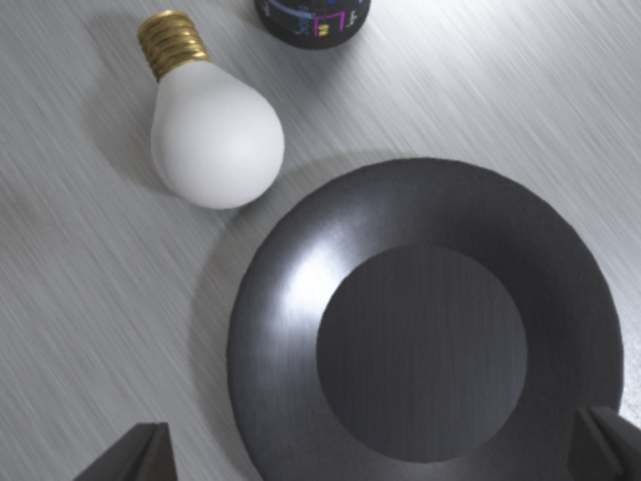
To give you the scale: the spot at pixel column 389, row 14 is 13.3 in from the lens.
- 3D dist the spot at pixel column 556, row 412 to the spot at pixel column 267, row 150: 7.9 in.
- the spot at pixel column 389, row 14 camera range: 13.3 in.
